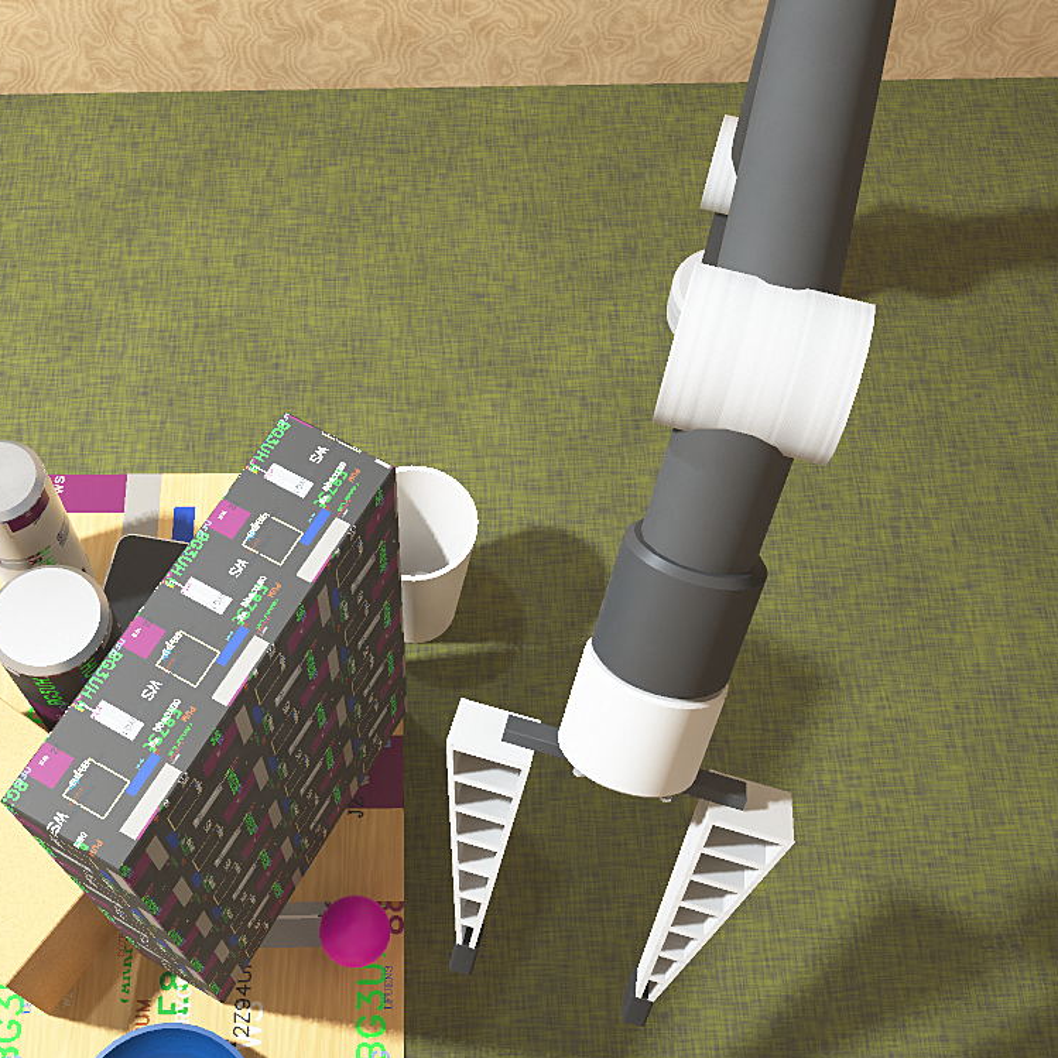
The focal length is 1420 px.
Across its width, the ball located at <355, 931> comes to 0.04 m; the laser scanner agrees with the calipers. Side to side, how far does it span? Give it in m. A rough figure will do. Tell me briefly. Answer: It's 0.04 m.
